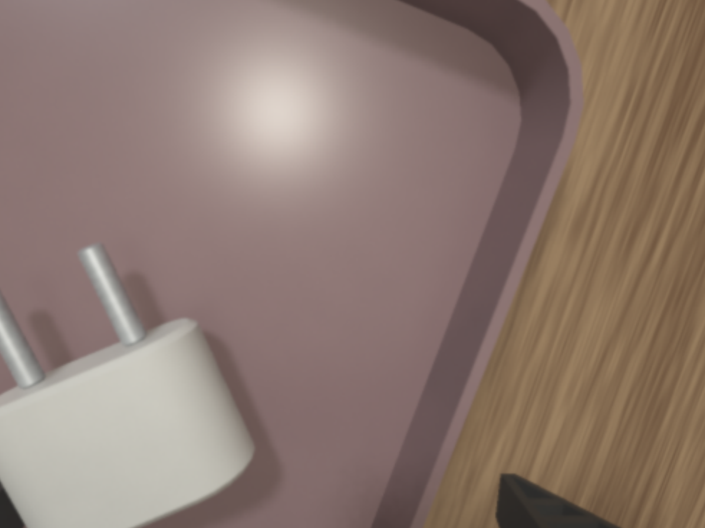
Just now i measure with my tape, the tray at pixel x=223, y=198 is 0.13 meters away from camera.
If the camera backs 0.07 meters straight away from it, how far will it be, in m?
0.2 meters.
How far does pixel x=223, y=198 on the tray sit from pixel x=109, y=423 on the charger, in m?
Around 0.058 meters.
